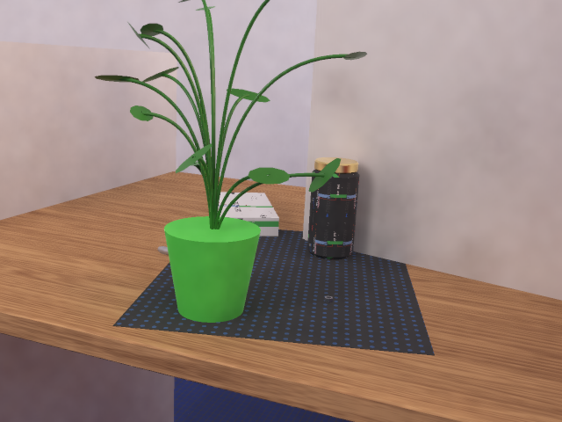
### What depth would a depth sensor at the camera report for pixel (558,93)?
0.767m

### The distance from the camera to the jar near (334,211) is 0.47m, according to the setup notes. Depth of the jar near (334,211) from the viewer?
0.47m

